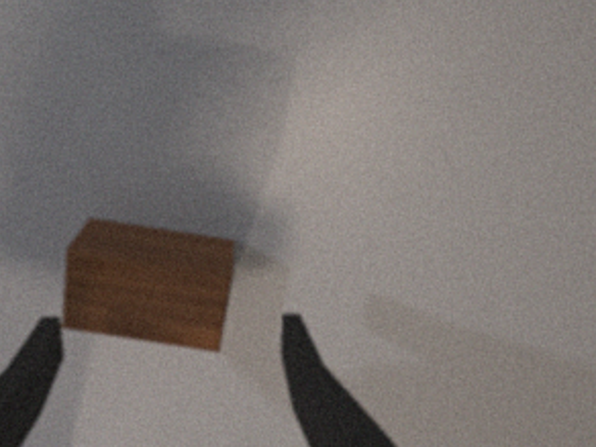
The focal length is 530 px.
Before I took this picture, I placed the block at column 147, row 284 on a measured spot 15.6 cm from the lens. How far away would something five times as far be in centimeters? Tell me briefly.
That comes to 78 cm.
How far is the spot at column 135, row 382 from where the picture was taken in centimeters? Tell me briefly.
That's 20.3 cm.
